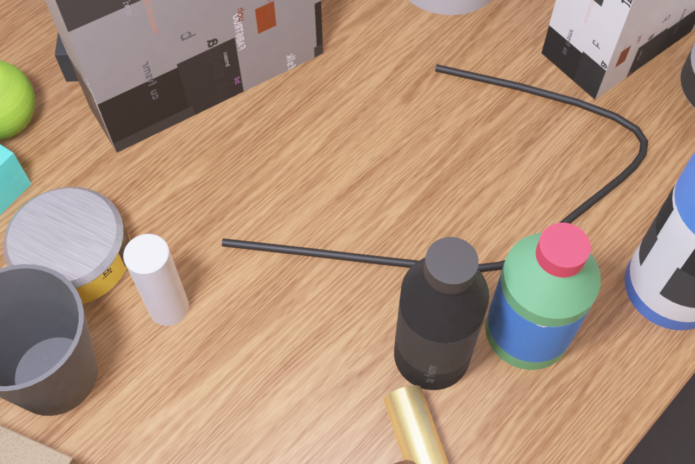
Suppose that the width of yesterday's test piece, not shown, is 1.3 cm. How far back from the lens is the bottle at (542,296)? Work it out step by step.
Real span: about 5.8 cm
Endpoints: (501, 272), (584, 318)
Apparent span = sqrt((584 - 501)^2 + (318 - 272)^2) = 95 px
Focal length: about 900 px
Distance = focal length * real span / apparent span = 900 * 5.8 / 95 = 54.9 cm
